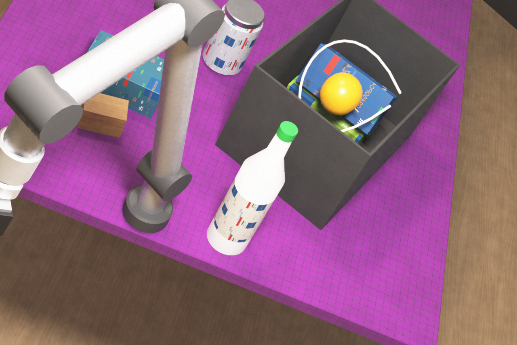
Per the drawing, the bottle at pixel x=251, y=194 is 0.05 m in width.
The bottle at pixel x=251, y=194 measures 0.05 m across.
